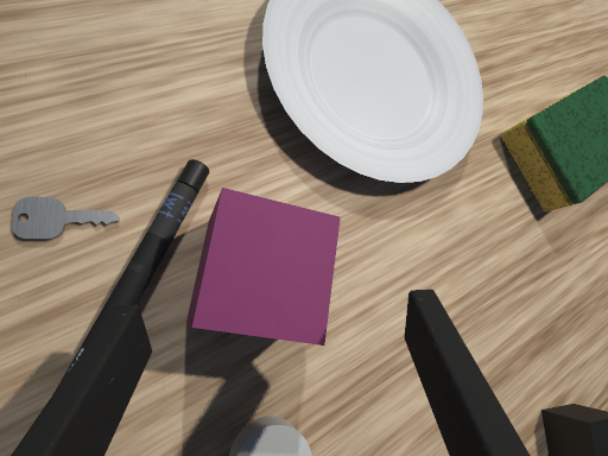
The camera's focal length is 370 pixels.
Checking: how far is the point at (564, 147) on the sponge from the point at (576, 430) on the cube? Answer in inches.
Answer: 7.1 inches.
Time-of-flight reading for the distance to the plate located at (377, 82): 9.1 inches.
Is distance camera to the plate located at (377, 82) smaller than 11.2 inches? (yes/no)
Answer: Yes.
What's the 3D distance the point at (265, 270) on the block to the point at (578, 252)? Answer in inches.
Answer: 9.9 inches.
